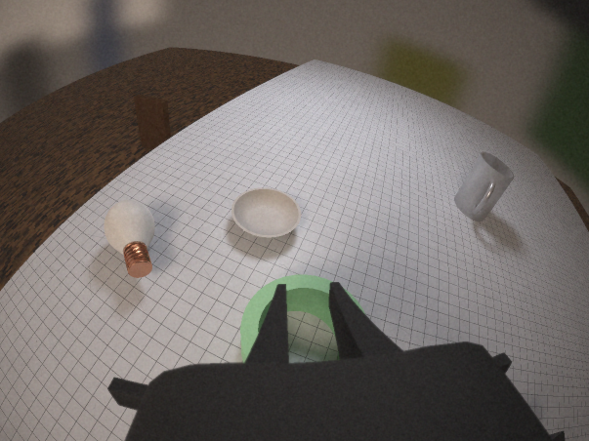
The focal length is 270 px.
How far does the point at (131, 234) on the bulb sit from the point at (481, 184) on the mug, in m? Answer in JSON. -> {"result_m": 0.492}
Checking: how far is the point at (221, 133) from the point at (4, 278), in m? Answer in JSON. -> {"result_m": 1.6}
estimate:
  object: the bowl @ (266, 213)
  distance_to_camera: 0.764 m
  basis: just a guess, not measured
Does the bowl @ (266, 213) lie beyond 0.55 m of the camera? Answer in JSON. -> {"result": false}
